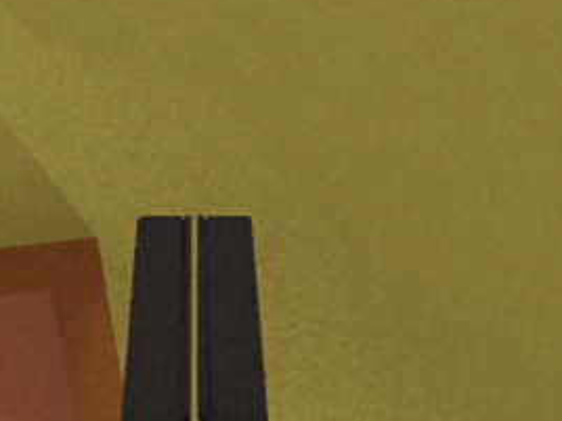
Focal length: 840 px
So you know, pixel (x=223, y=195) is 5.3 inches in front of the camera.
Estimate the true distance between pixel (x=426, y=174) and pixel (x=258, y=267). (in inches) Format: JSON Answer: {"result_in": 1.2}
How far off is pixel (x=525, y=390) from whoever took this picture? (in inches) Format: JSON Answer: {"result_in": 5.5}
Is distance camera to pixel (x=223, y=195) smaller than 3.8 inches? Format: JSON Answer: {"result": false}
